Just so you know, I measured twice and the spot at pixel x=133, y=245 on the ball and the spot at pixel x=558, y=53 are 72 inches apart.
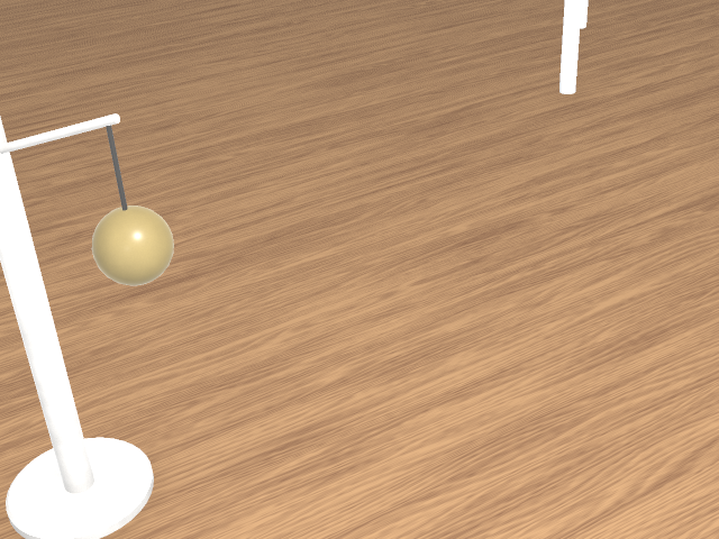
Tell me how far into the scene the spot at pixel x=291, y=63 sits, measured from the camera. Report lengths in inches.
About 98.3 inches.
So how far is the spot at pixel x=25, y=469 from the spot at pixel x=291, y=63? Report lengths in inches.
About 61.3 inches.
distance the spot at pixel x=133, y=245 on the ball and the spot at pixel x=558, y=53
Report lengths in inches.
72 inches.
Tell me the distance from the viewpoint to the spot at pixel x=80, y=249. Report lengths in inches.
About 66.4 inches.
